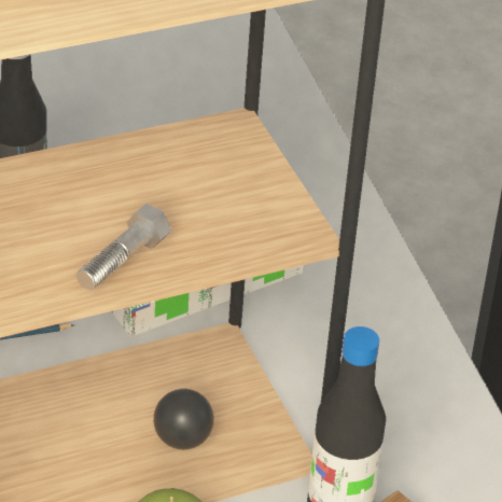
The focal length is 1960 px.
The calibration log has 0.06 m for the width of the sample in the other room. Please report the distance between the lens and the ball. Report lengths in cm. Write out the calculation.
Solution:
Actual span ≈ 5.6 cm
Edge pixels: (153, 419), (213, 419)
Apparent span = 213 - 153 = 60 px
Distance = focal length × actual span / apparent span = 1960 × 5.6 / 60 = 182.9 cm
